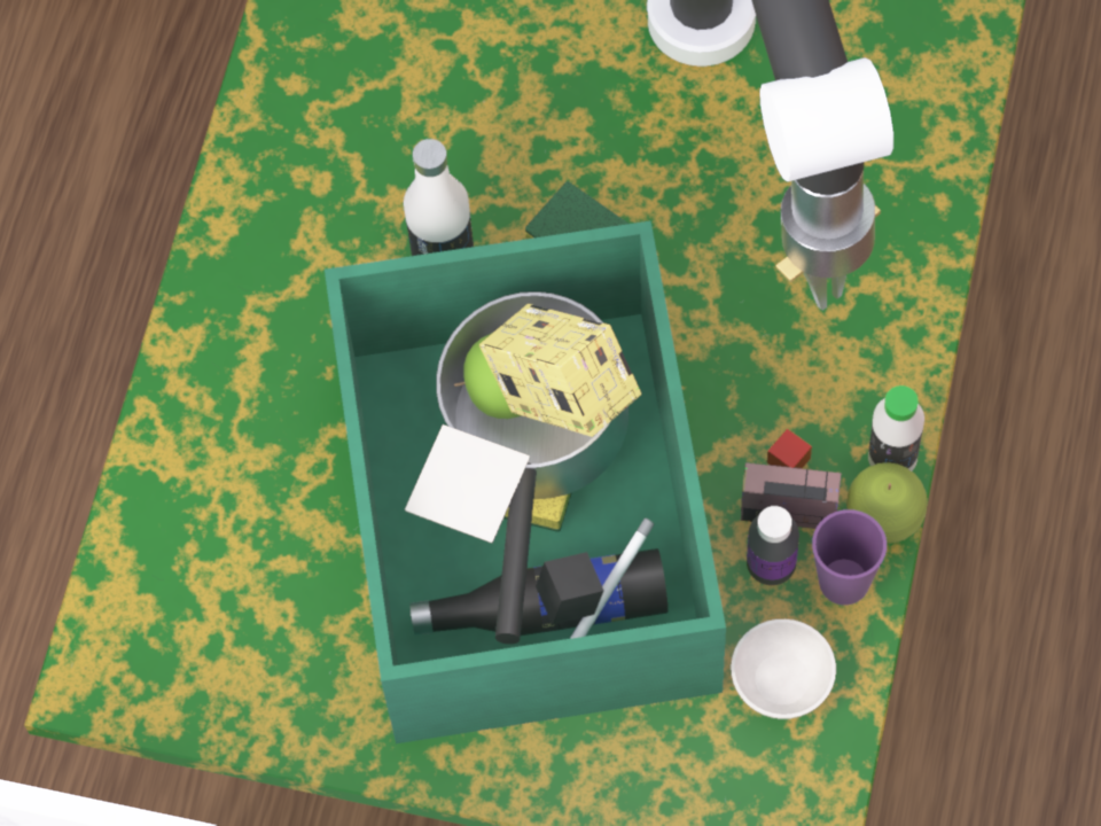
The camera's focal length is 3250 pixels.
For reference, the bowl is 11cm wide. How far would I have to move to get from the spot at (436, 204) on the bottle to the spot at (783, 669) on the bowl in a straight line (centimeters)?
62
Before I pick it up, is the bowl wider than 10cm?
Yes
